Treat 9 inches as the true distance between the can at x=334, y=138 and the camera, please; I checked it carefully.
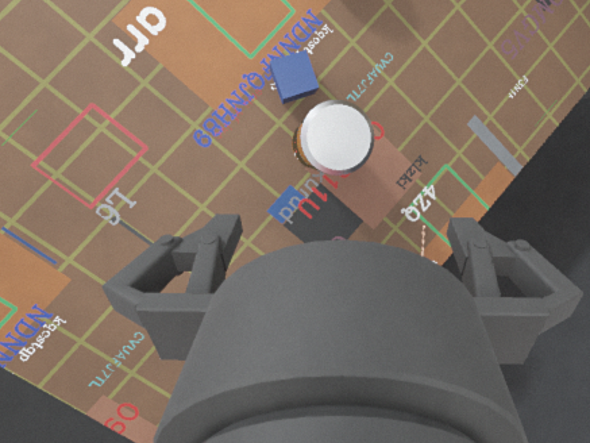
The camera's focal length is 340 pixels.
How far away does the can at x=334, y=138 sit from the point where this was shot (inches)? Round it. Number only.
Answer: 9
